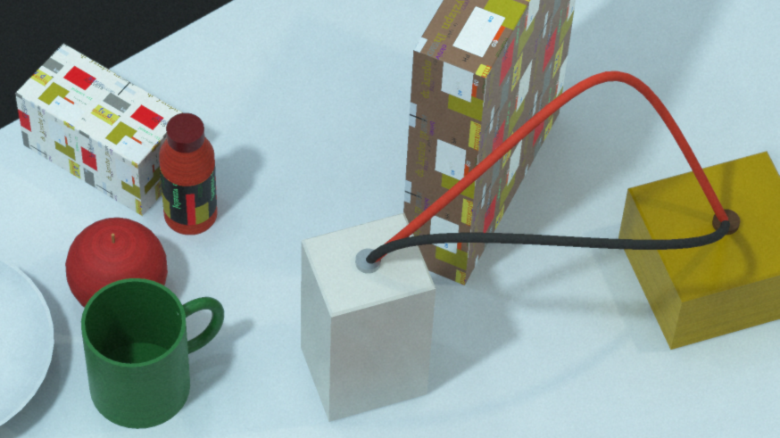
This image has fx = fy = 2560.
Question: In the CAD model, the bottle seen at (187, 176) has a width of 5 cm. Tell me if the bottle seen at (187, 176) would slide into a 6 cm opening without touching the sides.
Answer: yes

